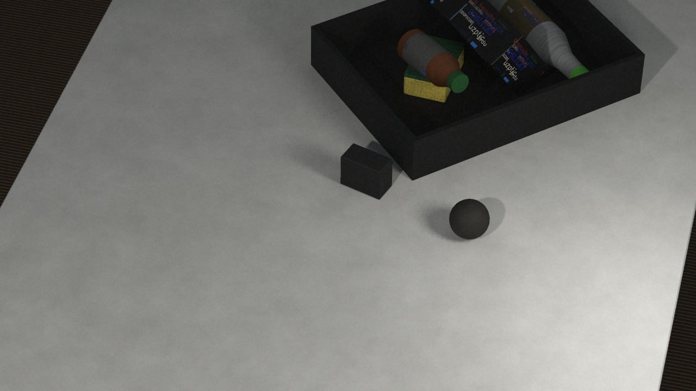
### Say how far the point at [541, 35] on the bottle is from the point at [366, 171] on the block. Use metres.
The distance is about 0.4 metres.

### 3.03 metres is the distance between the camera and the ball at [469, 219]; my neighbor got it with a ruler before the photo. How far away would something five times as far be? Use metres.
Going by the figure you gave, it's 15.15 metres.

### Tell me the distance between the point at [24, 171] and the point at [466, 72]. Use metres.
Straight line: 0.68 metres.

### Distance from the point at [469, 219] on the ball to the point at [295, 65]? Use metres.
It comes to 0.46 metres.

